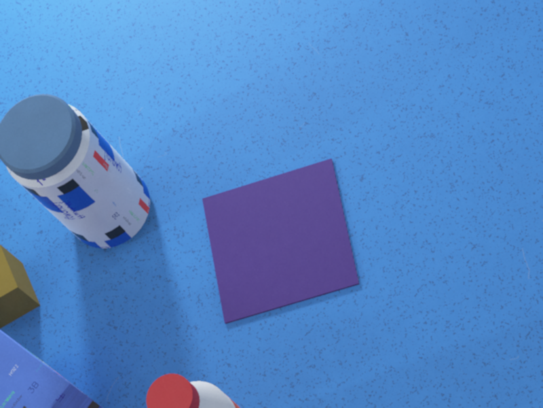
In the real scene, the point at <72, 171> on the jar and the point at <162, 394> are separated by 0.191 meters, point to point.
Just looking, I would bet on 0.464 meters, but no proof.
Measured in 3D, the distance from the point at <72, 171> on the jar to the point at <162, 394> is 0.191 meters.
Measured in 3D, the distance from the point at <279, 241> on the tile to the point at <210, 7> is 0.209 meters.
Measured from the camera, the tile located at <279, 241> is 1.274 meters away.
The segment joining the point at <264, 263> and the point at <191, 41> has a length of 0.198 meters.
